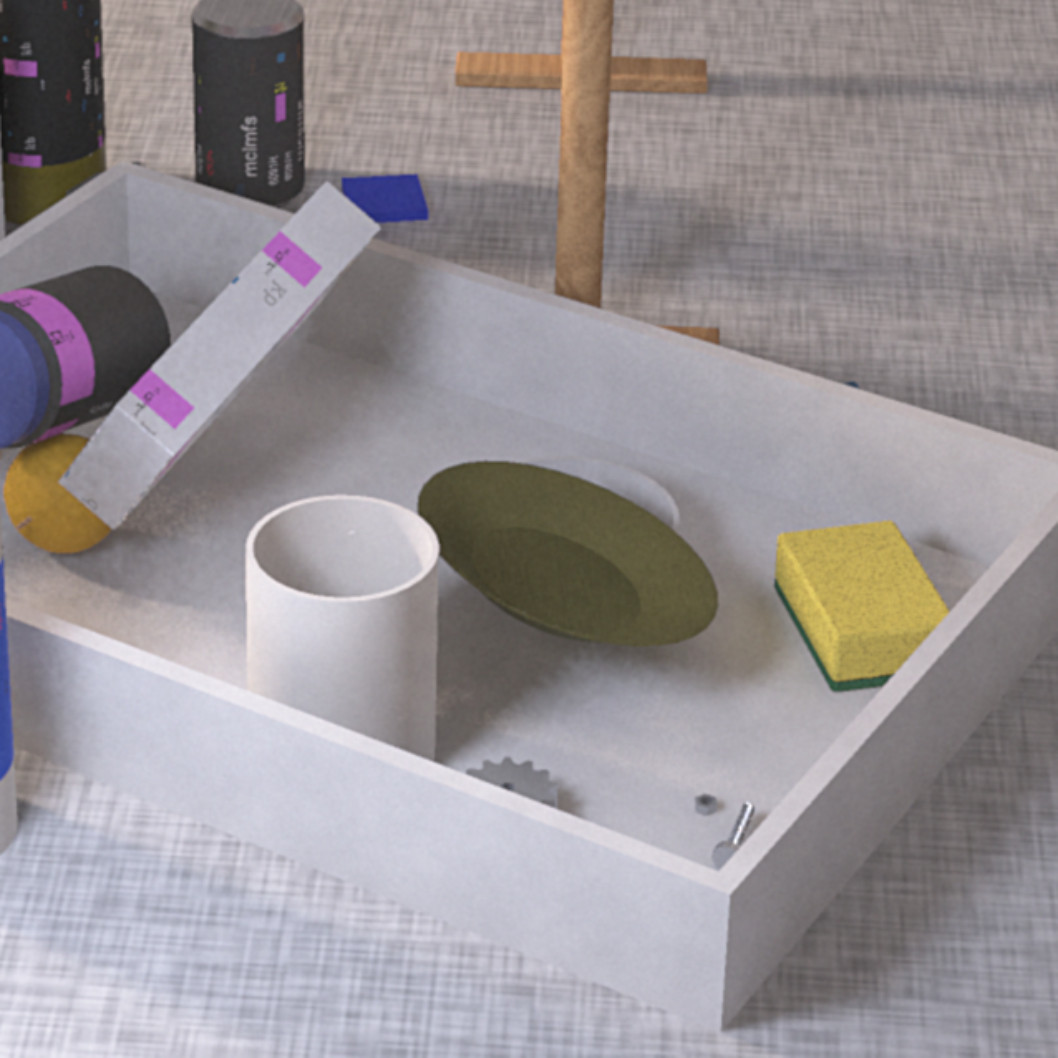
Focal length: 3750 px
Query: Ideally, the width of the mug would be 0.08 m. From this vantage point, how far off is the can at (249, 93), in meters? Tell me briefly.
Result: 2.19 m, roughly.
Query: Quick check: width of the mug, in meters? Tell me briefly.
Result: Around 0.09 m across.
